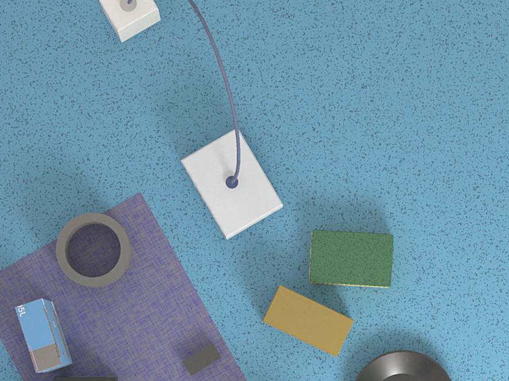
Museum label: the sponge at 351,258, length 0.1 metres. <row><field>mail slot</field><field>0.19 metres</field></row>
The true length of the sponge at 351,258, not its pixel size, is 0.1 metres.
